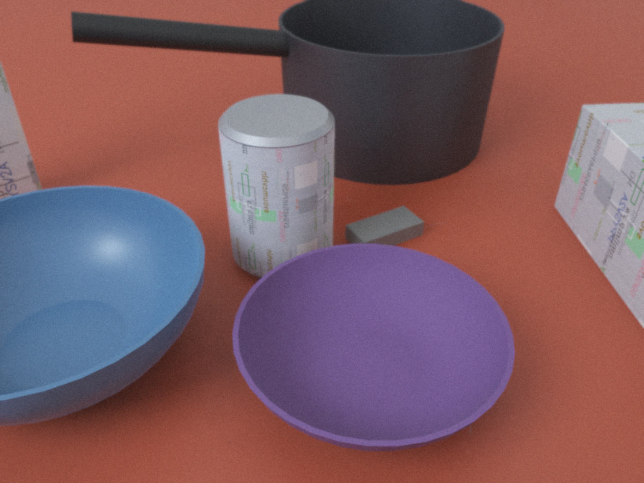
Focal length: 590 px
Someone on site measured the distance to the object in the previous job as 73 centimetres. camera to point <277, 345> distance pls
I'd say 34.4 centimetres.
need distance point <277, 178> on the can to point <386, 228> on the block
Close to 11.4 centimetres.
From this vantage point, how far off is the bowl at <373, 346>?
About 35.5 centimetres from the camera.
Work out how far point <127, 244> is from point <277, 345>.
They're about 13.6 centimetres apart.
